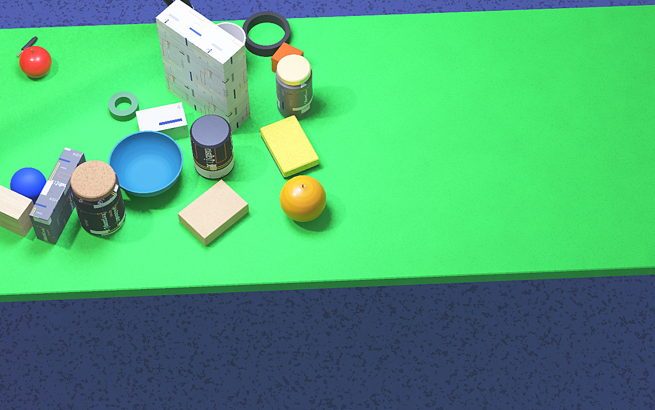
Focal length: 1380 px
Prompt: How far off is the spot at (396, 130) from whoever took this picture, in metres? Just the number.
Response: 2.59

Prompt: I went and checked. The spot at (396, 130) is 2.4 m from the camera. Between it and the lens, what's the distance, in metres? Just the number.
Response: 2.4

